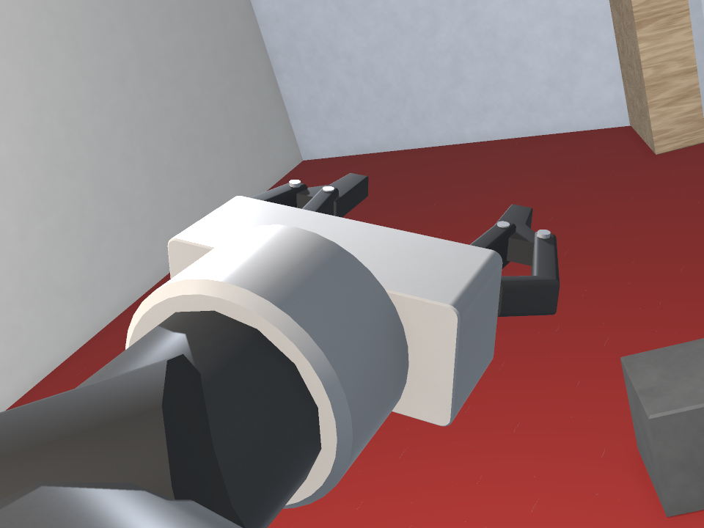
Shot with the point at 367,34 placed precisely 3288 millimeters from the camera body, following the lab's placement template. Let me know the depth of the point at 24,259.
That's 2534 millimeters.
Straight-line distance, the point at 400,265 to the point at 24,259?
It comes to 2453 millimeters.
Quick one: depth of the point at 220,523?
Depth: 136 millimeters.
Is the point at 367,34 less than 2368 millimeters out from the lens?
No.
